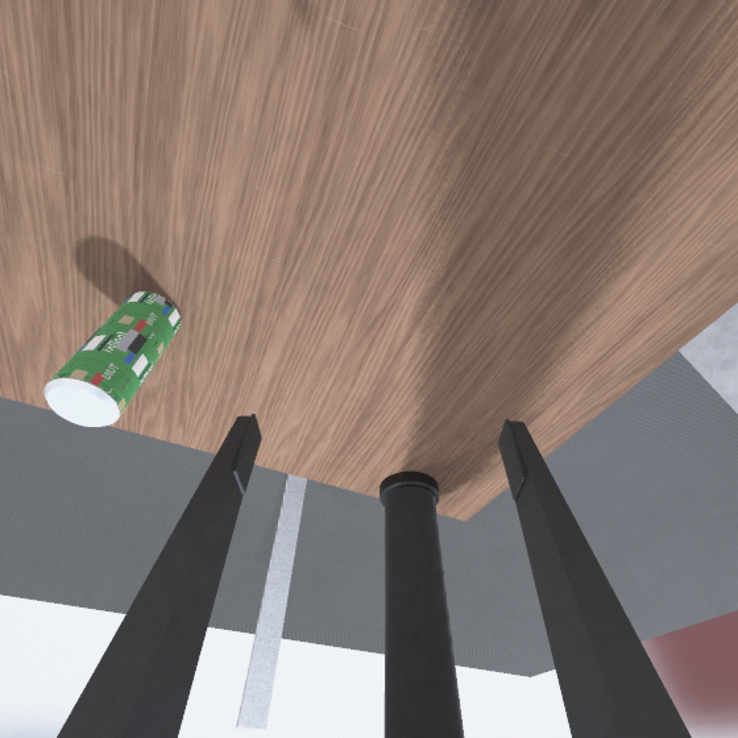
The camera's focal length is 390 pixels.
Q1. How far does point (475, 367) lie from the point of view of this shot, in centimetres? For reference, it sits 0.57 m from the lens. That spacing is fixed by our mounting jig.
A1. 57 centimeters

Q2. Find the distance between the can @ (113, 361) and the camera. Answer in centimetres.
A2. 40.3 centimeters

